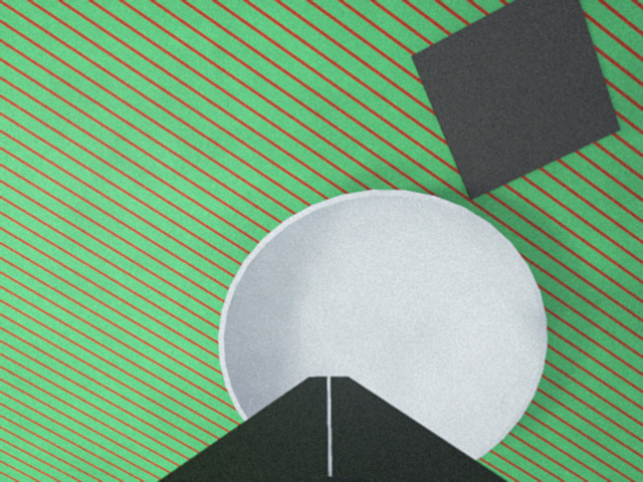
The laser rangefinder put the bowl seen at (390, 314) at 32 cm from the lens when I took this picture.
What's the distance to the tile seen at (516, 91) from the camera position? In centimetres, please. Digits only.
28
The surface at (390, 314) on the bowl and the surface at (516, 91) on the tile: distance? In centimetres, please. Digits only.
21
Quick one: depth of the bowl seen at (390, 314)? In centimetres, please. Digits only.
32
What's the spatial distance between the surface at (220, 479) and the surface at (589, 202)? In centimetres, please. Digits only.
35
